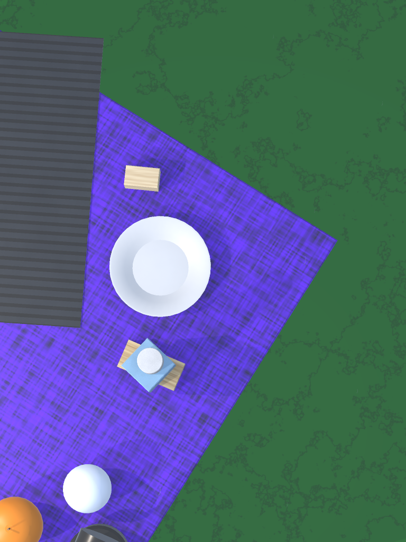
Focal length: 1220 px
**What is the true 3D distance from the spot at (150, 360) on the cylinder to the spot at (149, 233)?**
I'd say 0.22 m.

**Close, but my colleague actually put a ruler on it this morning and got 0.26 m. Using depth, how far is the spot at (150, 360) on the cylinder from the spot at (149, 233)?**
I get 0.26 m.

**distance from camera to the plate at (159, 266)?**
Depth: 2.1 m.

